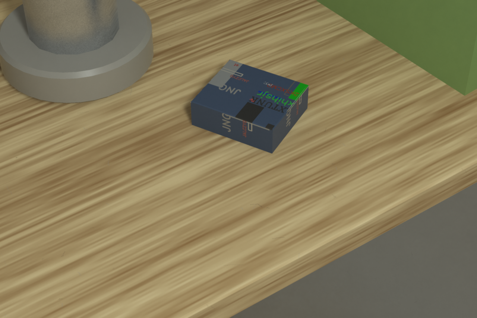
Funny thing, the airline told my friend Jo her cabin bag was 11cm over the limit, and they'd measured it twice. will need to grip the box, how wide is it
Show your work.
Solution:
Distance from the camera ≈ 84.2 cm
Edges: (203, 88), (296, 121)
Size in pixels = sqrt((296 - 203)^2 + (121 - 88)^2) = 99 px
Focal length ≈ 970 px
Real size = distance from the camera * size in pixels / focal length = 84.2 * 99 / 970 = 8.6 cm
